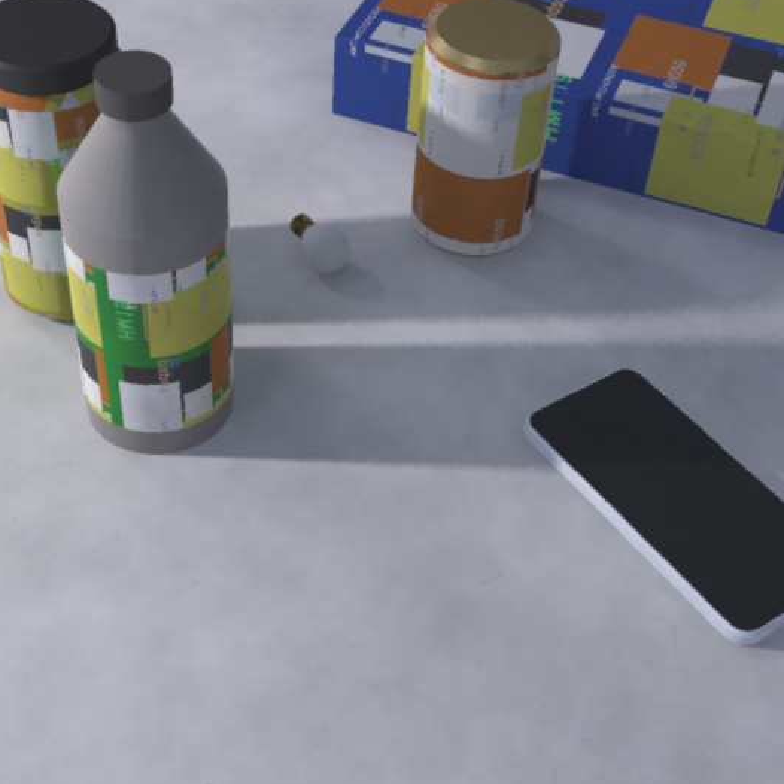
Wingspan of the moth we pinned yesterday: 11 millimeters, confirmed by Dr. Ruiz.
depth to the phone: 609 millimeters.
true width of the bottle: 66 millimeters.
